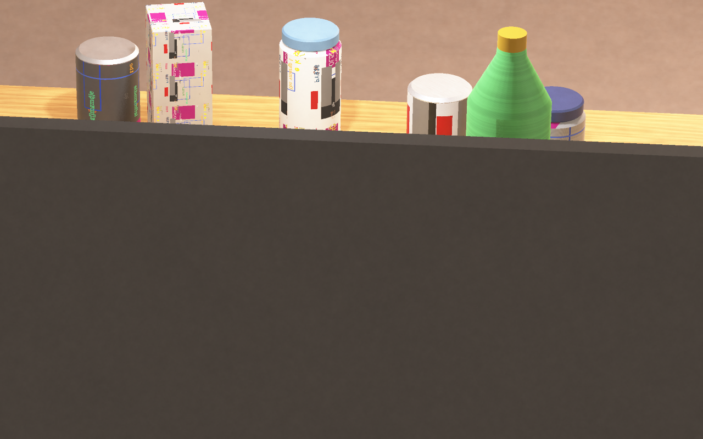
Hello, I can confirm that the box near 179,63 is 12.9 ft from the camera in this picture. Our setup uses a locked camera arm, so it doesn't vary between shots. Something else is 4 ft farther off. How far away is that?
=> 16.9 ft.
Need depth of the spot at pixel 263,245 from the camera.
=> 9.4 ft.
